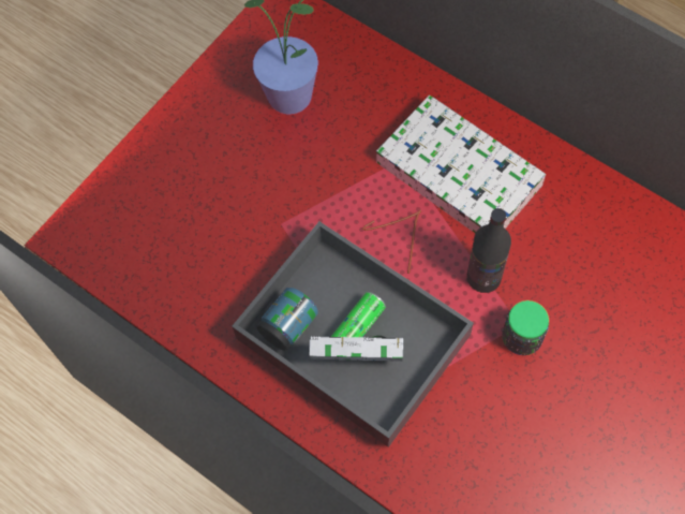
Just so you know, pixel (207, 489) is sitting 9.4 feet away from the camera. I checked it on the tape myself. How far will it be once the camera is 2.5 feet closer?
6.9 feet

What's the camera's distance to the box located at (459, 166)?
~7.8 feet

